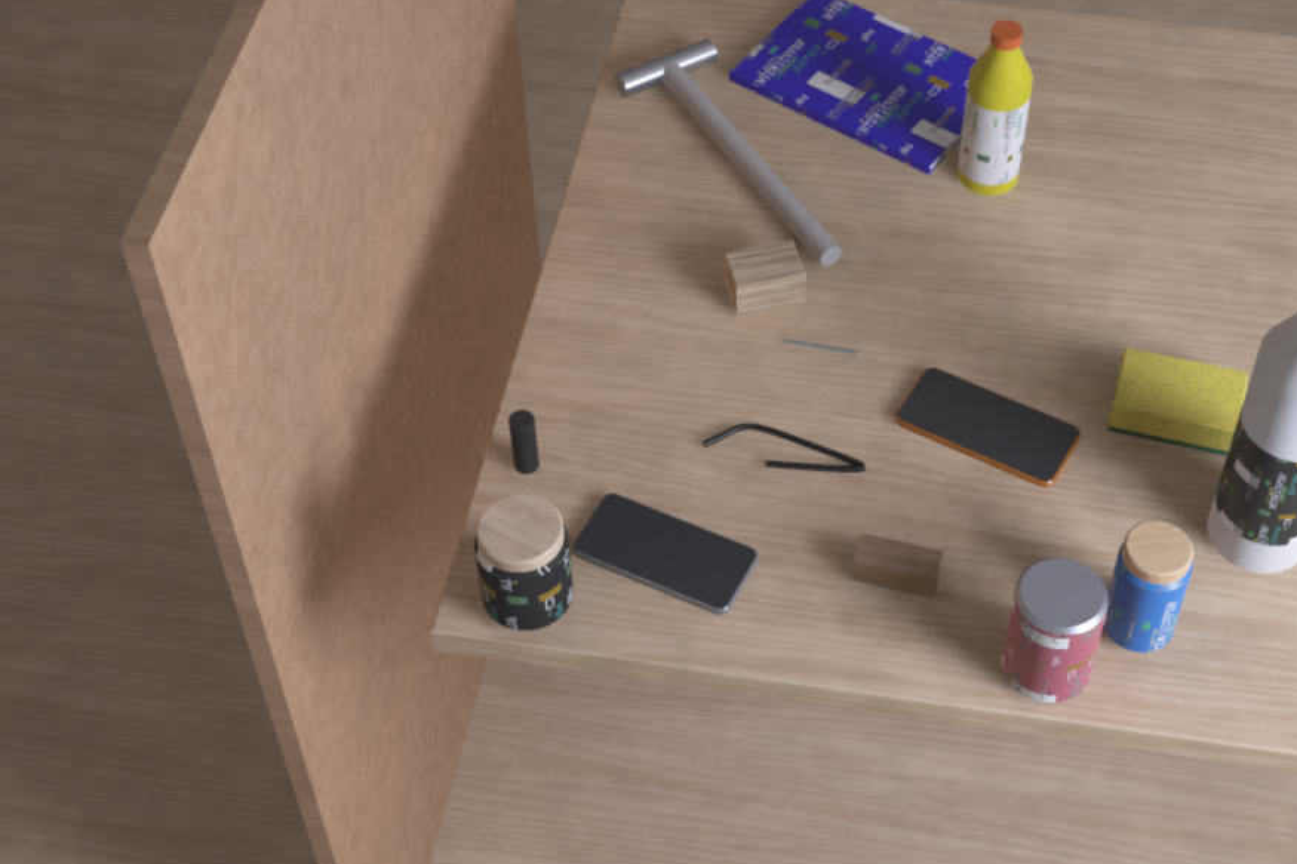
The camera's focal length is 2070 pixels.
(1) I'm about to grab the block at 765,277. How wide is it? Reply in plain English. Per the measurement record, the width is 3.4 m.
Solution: It looks closer to 0.07 m, so I'd double-check that 3.4 m.
